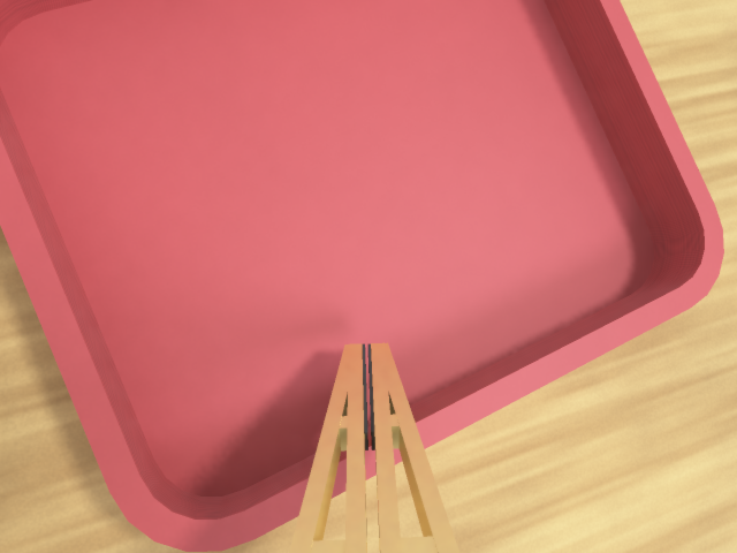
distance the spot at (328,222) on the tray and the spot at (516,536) about 105 mm
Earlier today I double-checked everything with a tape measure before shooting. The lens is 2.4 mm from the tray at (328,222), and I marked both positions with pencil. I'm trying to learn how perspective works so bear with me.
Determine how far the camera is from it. 2.4 mm can't be right. It looks like about 157 mm.
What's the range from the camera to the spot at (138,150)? about 148 mm
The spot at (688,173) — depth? about 163 mm
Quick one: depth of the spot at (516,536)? about 160 mm
